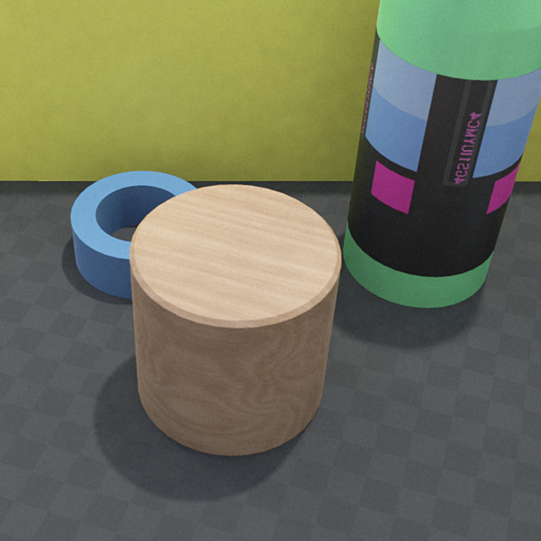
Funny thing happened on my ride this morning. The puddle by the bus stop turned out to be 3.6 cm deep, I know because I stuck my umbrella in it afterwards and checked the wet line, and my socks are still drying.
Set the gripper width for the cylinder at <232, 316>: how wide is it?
5.6 cm
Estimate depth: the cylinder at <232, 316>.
24.2 cm
